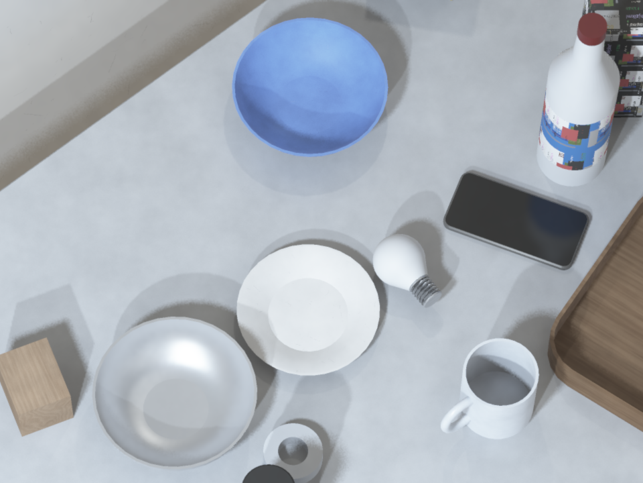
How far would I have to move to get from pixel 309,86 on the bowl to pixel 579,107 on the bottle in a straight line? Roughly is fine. 0.4 m
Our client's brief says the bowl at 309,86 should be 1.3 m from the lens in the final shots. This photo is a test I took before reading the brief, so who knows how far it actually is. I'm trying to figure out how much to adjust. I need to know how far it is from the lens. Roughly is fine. 3.9 m
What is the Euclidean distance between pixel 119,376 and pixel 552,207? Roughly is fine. 0.5 m
